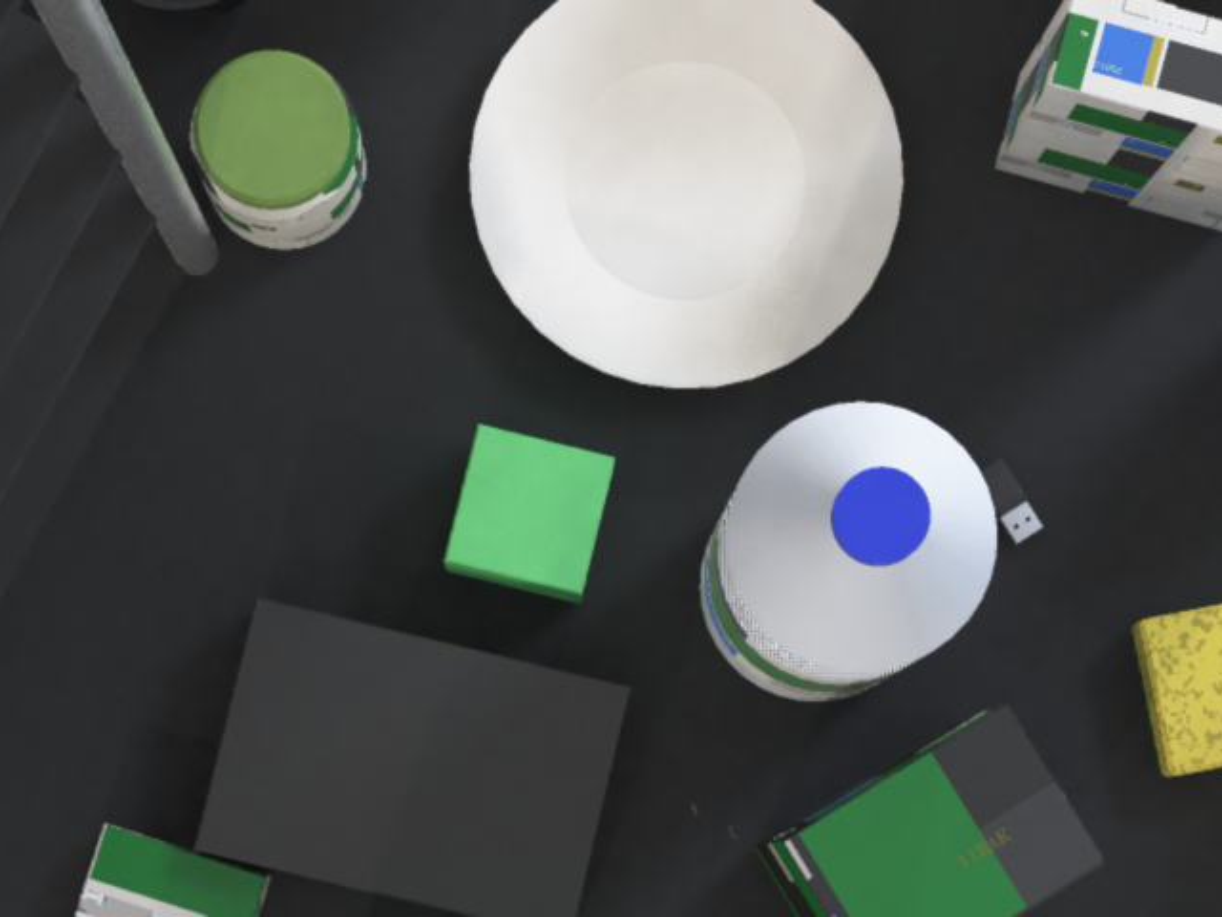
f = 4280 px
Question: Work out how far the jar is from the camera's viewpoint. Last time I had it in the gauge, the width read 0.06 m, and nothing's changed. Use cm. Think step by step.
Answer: Real span = 6.0 cm, as given
Endpoints: (198, 169), (357, 129)
Span in the image = √((357 - 198)² + (169 - 129)²) = 164 px
Distance from the camera = focal length · real span / span in the image = 4280 · 6.0 / 164 = 156.6 cm
